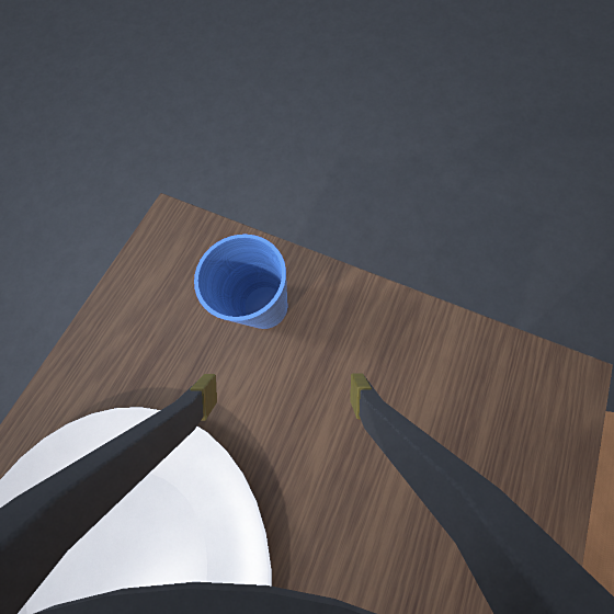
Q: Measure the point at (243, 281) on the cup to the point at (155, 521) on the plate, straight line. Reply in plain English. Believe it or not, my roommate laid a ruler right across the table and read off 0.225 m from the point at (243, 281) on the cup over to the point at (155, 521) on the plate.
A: No need to estimate: it's 0.225 m.
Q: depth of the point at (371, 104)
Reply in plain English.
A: Depth: 1.136 m.
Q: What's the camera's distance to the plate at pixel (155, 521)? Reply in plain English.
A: That's 0.216 m.
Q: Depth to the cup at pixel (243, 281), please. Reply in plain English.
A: 0.245 m from the camera.
